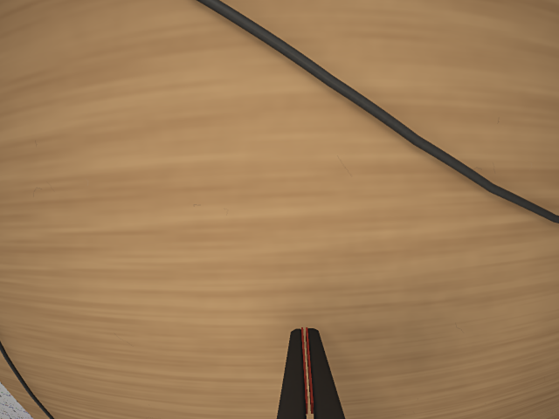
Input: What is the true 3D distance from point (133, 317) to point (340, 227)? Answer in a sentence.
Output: Between point (133, 317) and point (340, 227), the distance is 10 cm.
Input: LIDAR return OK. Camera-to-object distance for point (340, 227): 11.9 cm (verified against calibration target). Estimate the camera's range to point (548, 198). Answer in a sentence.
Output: The scene depth at point (548, 198) is 11.2 cm.
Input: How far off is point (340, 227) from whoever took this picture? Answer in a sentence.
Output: Relative to the camera, point (340, 227) sits at a depth of 11.9 cm.
